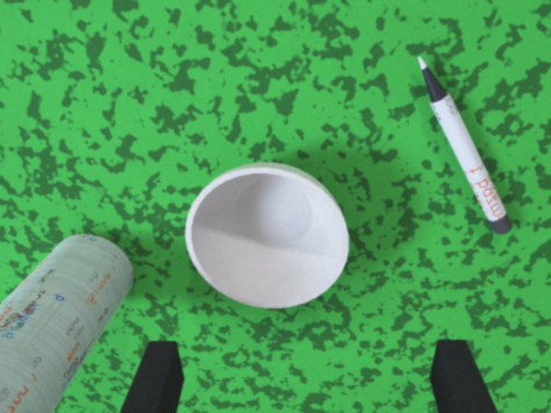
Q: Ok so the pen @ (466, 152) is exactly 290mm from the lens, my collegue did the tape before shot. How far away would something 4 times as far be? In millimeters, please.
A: 1160
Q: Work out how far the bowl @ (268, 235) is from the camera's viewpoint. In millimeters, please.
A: 343
